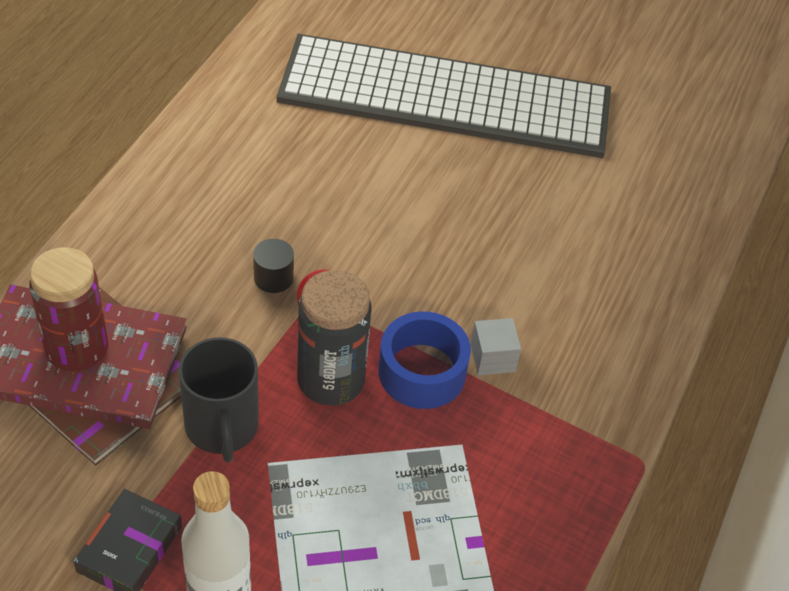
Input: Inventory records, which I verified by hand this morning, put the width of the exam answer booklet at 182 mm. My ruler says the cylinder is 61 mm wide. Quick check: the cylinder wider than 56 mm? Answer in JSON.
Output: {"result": true}
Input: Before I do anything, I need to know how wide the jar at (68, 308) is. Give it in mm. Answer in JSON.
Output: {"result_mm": 89}
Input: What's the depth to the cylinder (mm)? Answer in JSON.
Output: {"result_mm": 2027}
